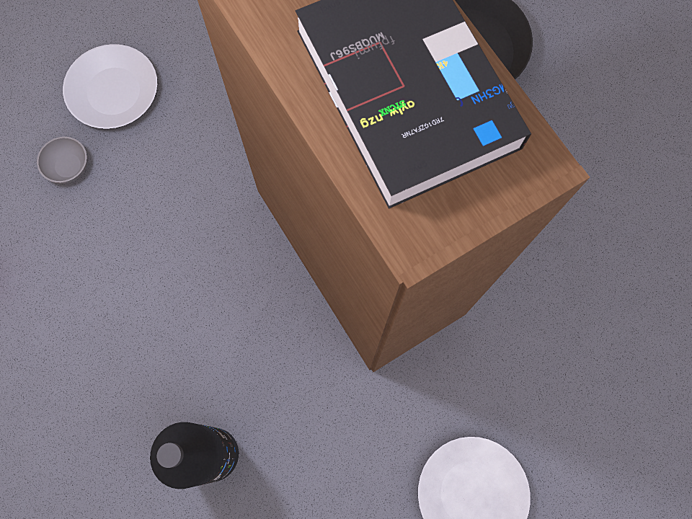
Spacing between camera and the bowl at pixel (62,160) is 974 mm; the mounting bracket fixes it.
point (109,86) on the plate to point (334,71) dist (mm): 655
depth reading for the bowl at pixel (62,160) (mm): 974
